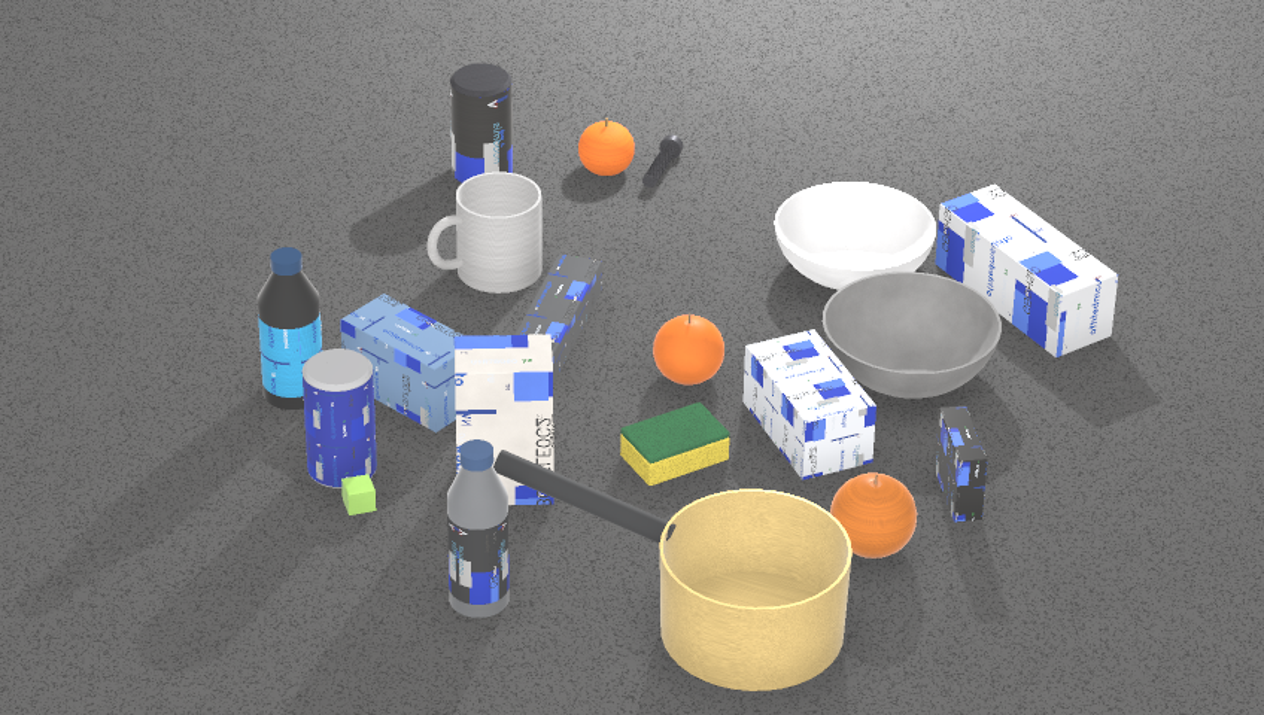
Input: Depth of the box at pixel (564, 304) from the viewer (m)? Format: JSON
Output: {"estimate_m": 3.38}
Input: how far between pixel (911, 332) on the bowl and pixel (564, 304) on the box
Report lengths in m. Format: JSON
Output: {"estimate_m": 0.35}
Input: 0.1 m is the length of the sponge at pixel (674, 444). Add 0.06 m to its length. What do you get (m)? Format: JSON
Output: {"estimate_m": 0.16}
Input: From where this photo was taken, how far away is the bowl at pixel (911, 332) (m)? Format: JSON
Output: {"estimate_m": 3.49}
